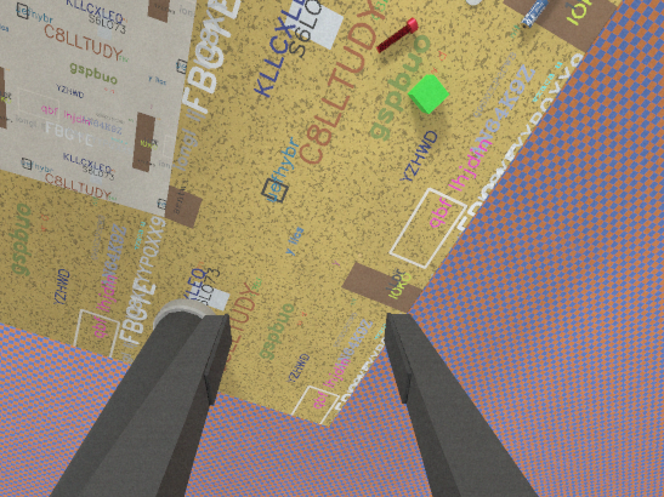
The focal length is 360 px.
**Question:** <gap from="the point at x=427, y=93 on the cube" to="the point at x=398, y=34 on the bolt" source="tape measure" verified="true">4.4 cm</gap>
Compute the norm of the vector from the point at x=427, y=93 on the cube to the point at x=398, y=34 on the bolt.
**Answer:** I get 4.4 cm.

